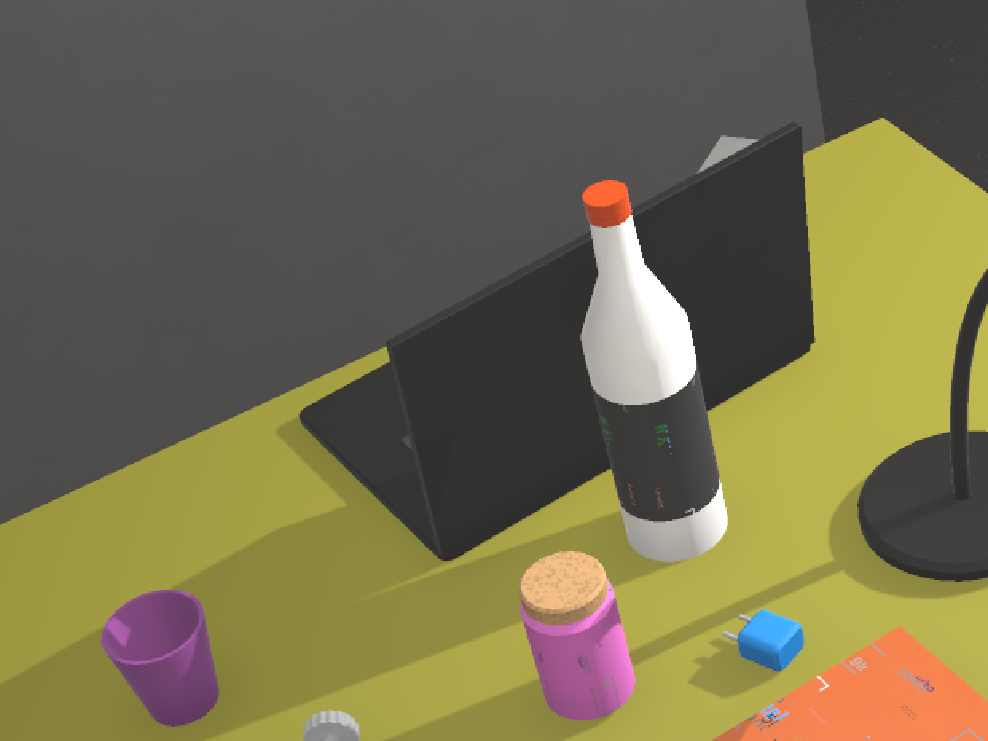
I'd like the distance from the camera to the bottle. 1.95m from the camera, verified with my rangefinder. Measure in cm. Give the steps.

Distance from the camera = 195.0 cm (given)
No estimate is needed, so the answer is 195.0 cm.
